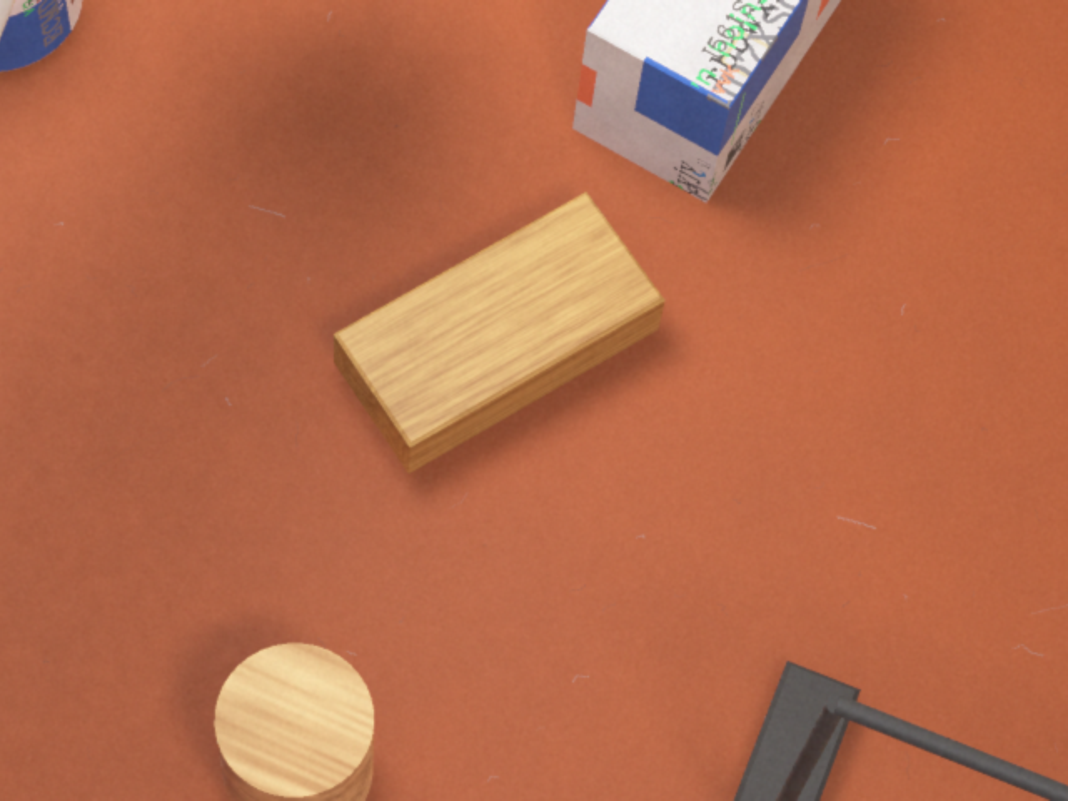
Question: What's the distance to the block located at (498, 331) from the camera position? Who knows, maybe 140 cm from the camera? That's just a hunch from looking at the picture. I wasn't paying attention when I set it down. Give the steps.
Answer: True size ≈ 6.1 cm
Edge pixels: (460, 264), (537, 397)
Apparent size = √((537 − 460)² + (397 − 264)²) = 154 px
Focal length ≈ 2890 px
Depth = focal length × true size / apparent size = 2890 × 6.1 / 154 = 114.5 cm
